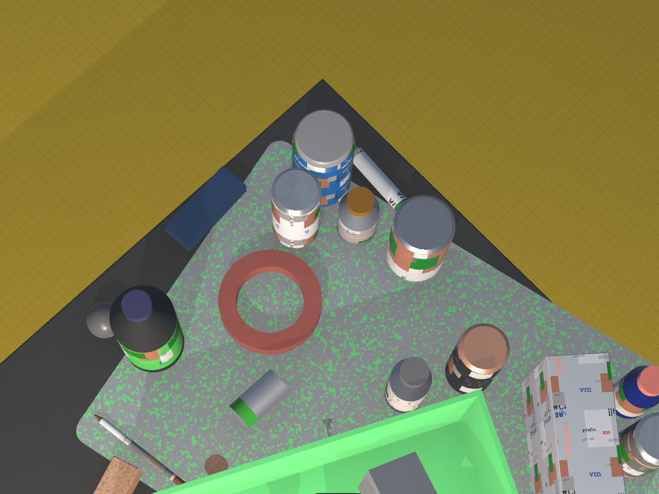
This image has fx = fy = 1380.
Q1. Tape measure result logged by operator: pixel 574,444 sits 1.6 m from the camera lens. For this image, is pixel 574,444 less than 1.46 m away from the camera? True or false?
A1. False

